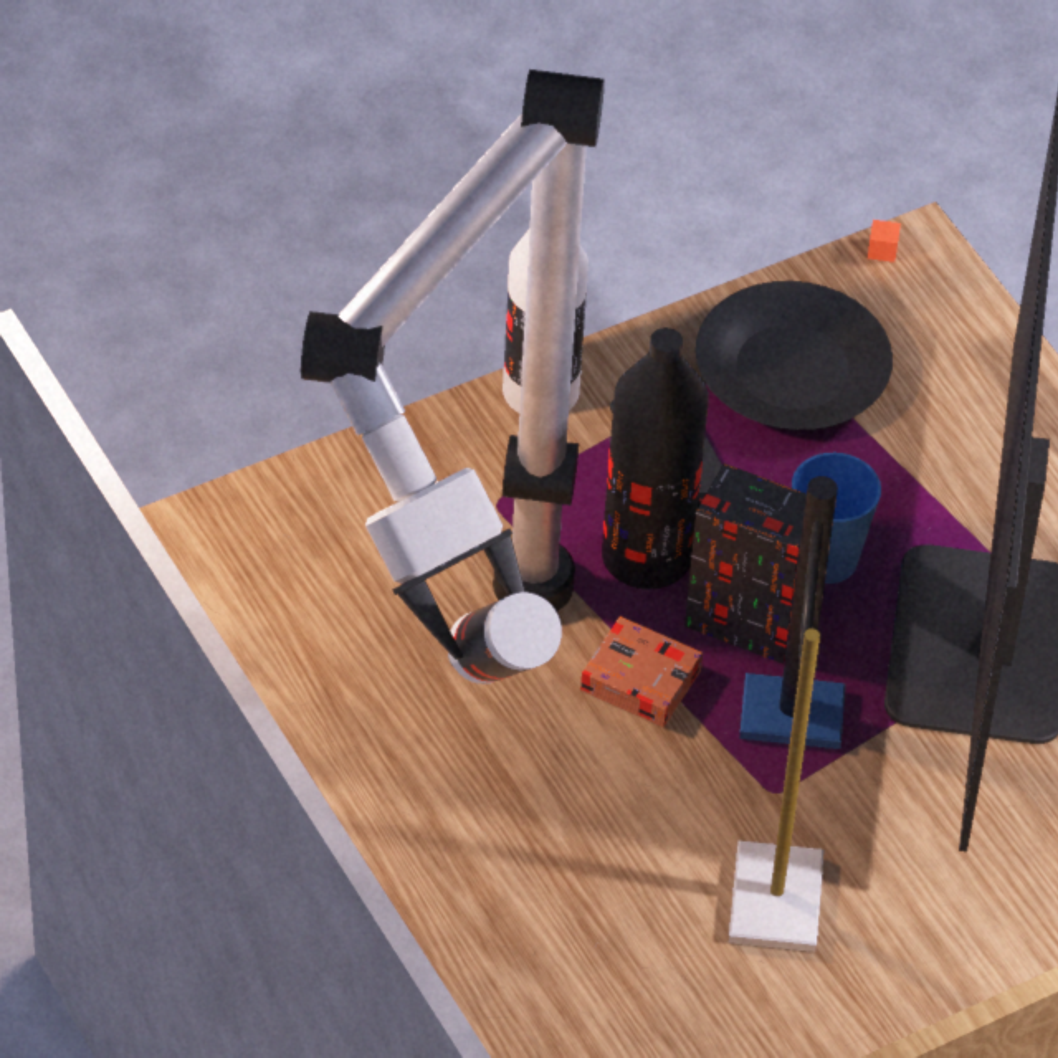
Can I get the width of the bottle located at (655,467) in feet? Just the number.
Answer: 0.3
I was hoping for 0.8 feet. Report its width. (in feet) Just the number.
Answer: 0.3
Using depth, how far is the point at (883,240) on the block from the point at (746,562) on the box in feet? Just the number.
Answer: 1.8
